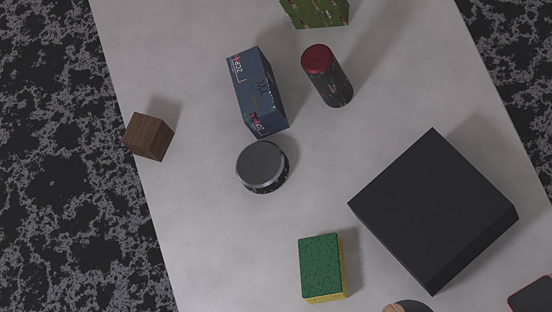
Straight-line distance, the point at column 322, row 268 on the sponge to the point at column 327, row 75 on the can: 0.3 m.
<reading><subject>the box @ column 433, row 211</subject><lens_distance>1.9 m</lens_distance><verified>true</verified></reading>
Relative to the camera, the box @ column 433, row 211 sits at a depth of 1.9 m.
